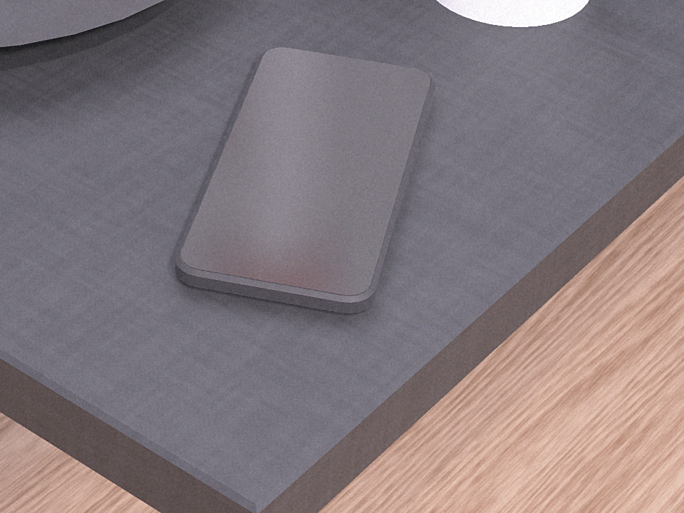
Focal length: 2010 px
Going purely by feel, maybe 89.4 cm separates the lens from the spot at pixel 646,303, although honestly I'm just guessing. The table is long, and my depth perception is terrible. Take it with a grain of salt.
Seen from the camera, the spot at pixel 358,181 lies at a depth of 74.5 cm.
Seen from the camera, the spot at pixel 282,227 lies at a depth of 72.1 cm.
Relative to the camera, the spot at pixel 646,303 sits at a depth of 176.7 cm.
